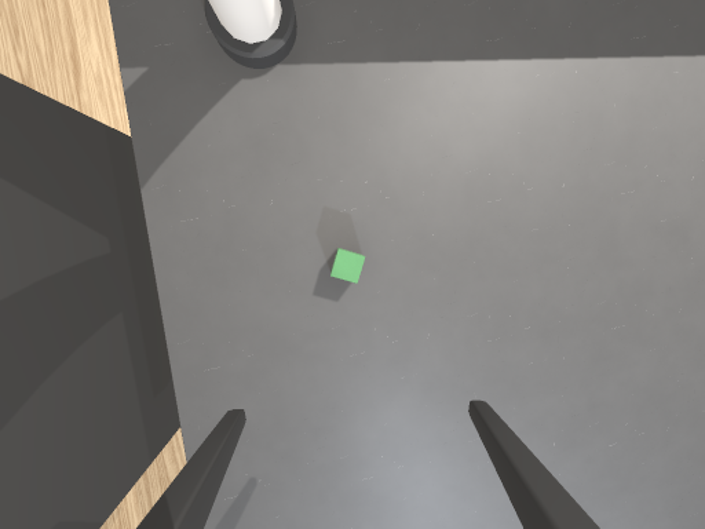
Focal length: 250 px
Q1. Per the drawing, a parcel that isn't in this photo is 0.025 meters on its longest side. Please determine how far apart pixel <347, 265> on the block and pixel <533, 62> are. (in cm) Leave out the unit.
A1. 33.1

